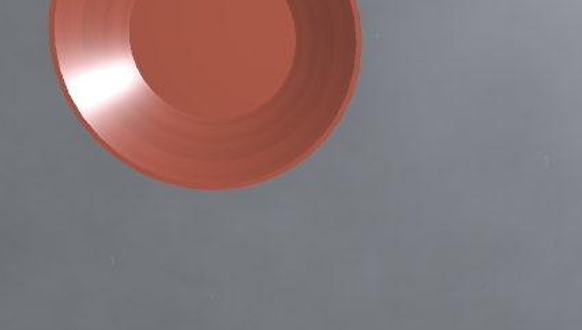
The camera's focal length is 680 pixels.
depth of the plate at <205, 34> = 14.5 inches
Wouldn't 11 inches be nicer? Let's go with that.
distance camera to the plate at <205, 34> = 14.5 inches
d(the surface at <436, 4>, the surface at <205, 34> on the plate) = 5 inches
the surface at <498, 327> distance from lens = 16.6 inches
